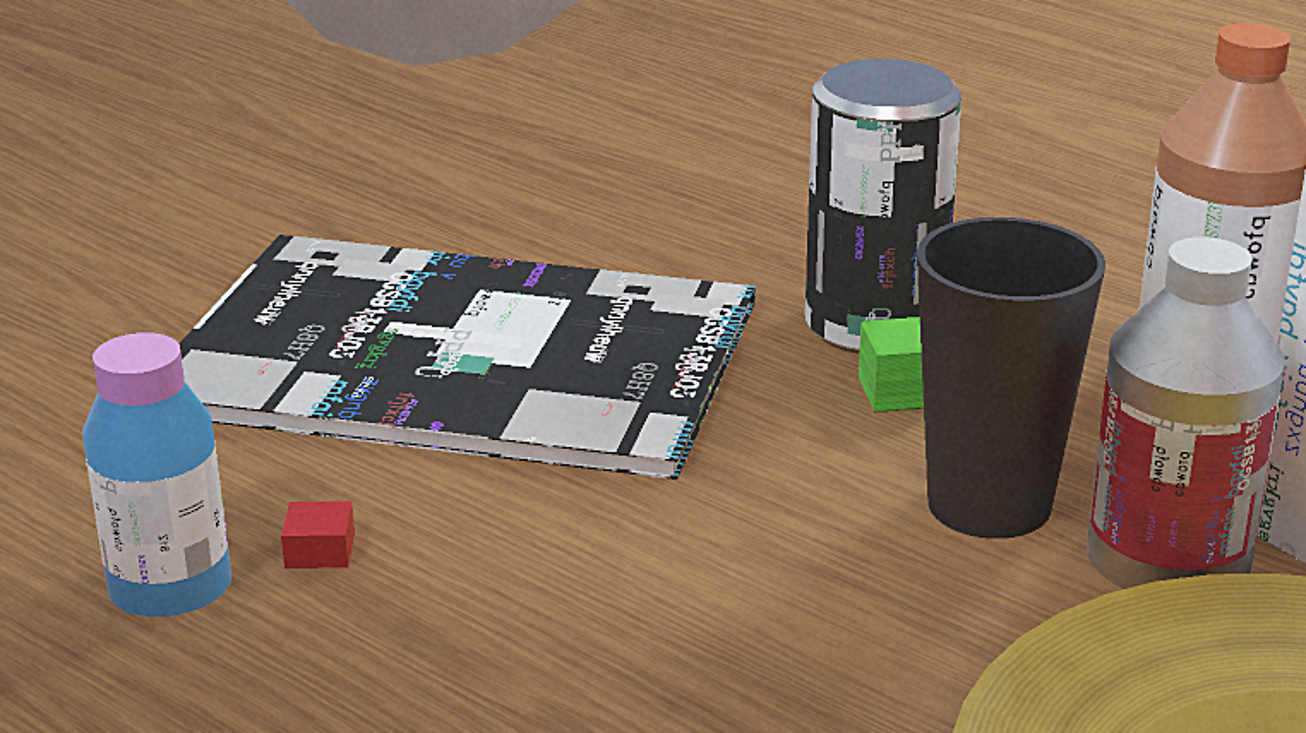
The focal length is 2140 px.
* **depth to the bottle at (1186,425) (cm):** 78
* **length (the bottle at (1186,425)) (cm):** 13
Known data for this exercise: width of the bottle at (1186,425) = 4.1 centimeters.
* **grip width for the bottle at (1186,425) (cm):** 4.1
